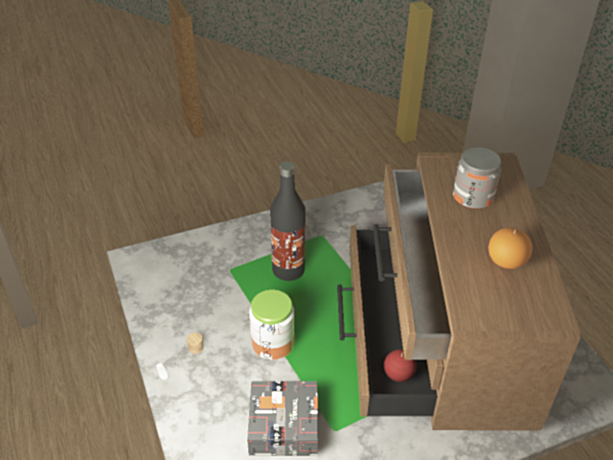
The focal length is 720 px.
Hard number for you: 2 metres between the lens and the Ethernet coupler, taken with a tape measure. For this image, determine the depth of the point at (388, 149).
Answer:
3.59 metres from the camera.
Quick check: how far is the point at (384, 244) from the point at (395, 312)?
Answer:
roughly 0.2 metres
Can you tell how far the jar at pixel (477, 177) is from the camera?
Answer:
Looks like 1.35 metres.
